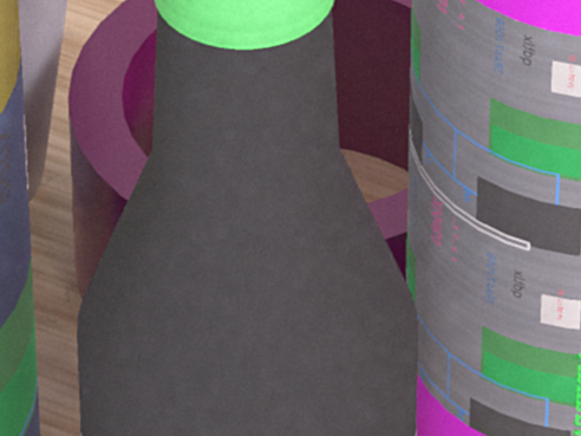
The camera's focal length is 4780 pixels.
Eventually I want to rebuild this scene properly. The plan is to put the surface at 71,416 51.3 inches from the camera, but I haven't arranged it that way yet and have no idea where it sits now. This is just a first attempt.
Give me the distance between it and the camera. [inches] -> 40.2 inches
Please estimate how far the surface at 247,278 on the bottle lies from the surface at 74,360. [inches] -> 9.2 inches
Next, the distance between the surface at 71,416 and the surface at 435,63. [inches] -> 5.9 inches
